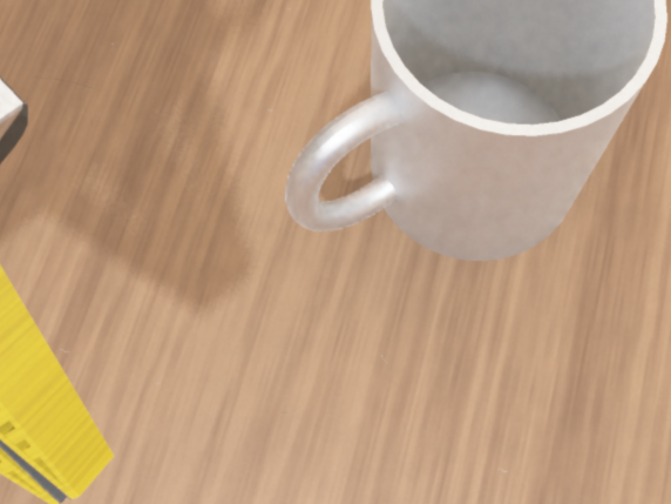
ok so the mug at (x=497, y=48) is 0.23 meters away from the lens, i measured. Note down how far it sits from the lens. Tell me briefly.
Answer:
The stated value is 0.23 meters.
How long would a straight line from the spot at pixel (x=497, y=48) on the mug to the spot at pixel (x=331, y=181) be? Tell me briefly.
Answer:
0.057 meters
